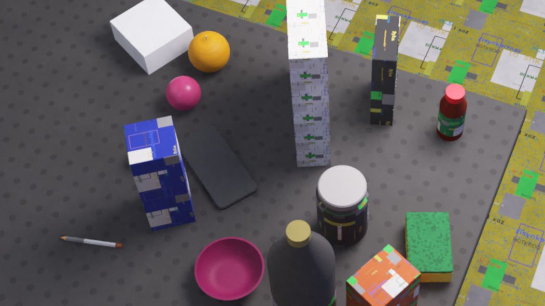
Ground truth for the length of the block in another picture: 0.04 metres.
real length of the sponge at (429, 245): 0.11 metres.
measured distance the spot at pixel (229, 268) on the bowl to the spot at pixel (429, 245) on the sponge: 0.31 metres.
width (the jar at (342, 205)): 0.08 metres.
